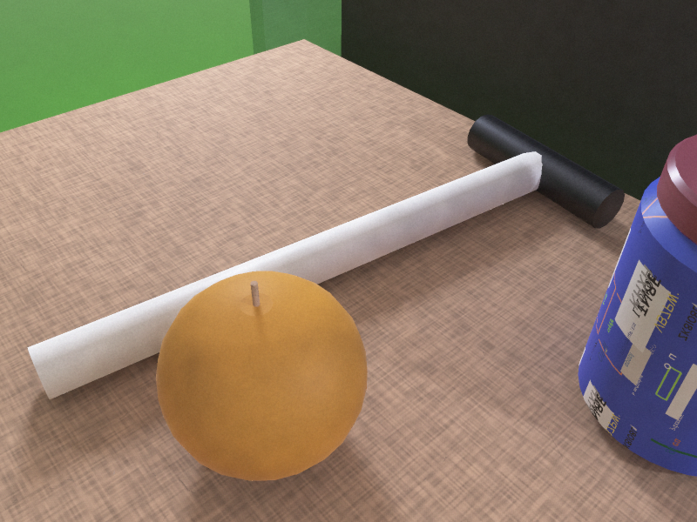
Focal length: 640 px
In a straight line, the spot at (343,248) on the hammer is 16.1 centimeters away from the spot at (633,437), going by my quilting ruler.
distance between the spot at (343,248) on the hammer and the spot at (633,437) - 16.1 centimeters
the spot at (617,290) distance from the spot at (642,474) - 7.8 centimeters
